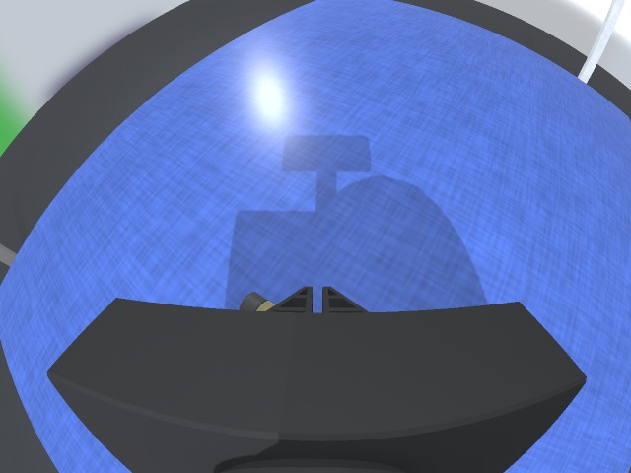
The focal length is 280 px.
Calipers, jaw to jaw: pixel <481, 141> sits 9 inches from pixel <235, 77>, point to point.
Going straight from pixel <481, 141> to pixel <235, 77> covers 9 inches.
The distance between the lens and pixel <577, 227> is 5.4 inches.
